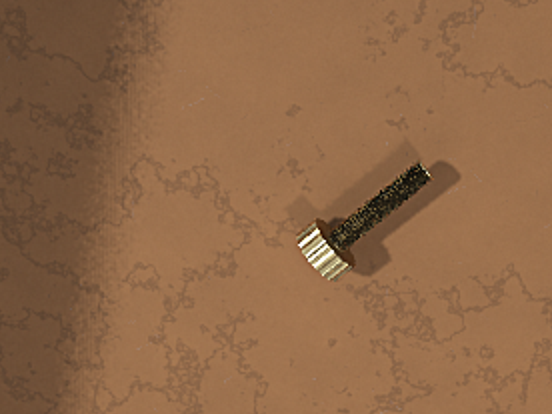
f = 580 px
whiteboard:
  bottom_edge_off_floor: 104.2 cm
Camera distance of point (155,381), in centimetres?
42.5
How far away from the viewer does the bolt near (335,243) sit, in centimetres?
34.9
